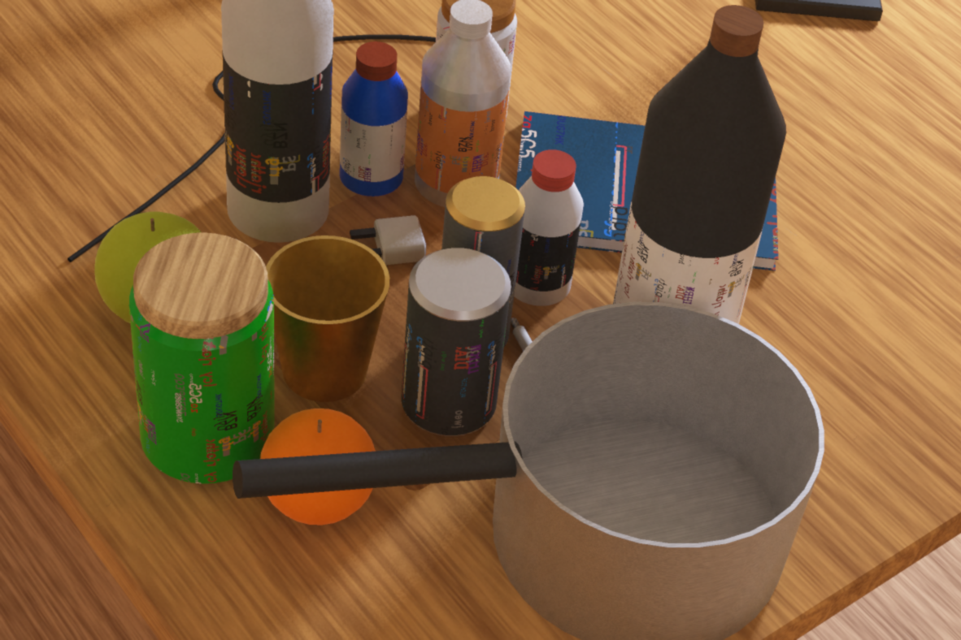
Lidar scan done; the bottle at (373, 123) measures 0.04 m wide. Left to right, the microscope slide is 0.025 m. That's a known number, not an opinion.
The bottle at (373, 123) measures 0.04 m across.
